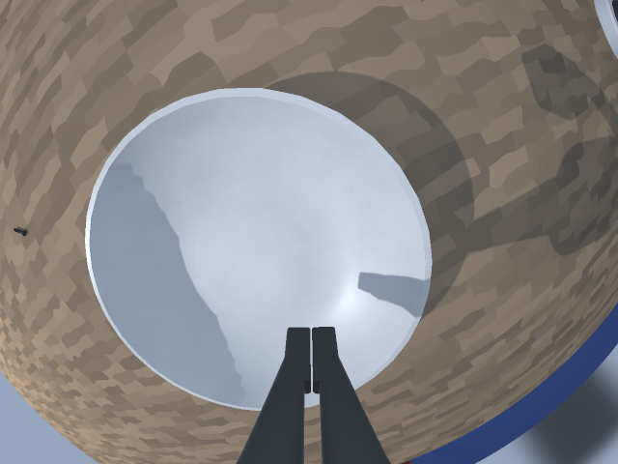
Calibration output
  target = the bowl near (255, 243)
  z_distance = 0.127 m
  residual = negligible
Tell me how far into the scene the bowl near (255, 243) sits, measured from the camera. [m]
The camera is 0.127 m from the bowl near (255, 243).
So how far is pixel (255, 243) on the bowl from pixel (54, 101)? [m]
Straight line: 0.172 m.
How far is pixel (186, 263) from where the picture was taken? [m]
That's 0.129 m.
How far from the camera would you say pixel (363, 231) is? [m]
The camera is 0.117 m from pixel (363, 231).
